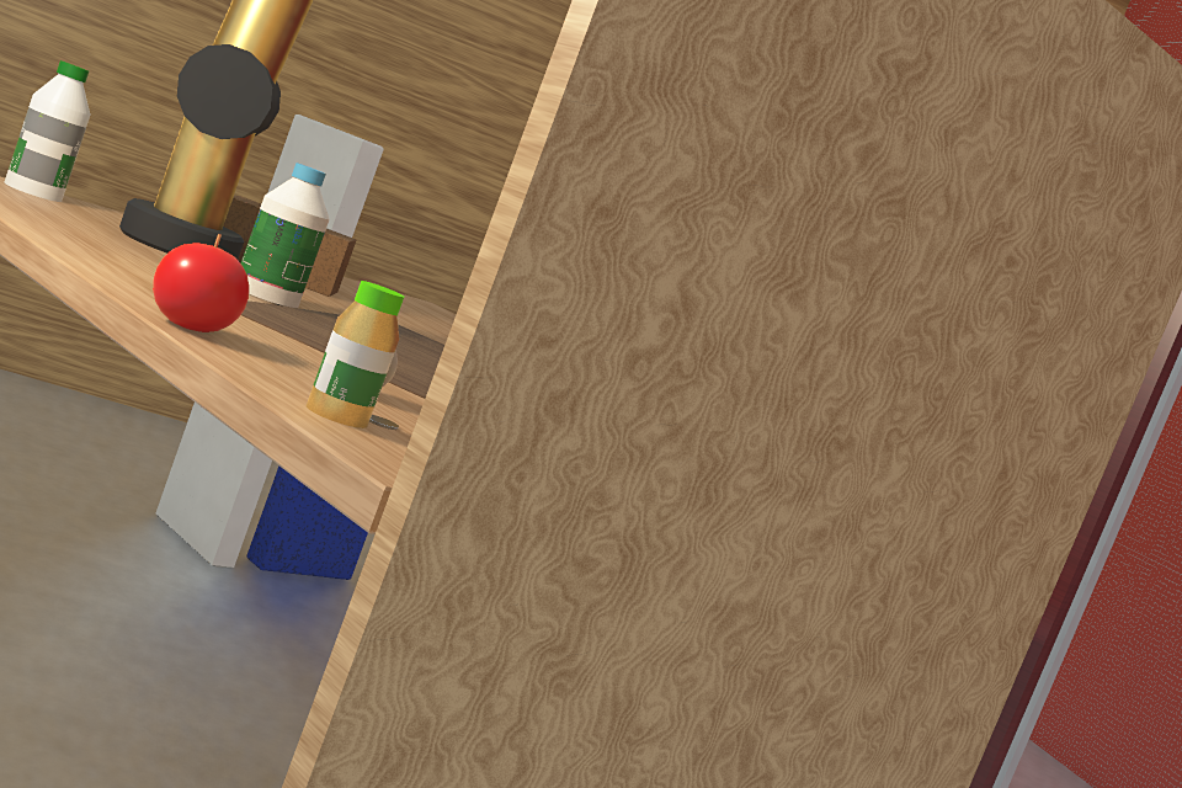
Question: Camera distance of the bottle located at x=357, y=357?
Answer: 93 cm

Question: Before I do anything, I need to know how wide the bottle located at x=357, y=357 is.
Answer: 4.1 cm

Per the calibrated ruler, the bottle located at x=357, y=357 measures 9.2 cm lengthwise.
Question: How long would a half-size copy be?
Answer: 4.6 cm

